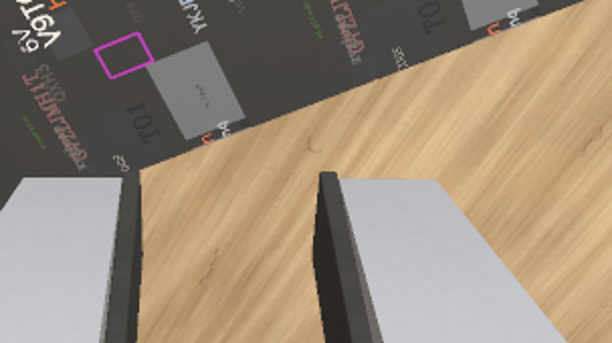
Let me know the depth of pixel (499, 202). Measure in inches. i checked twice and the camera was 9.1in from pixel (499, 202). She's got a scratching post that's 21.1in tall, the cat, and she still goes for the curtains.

9.1

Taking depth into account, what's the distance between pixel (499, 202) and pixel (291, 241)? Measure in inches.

2

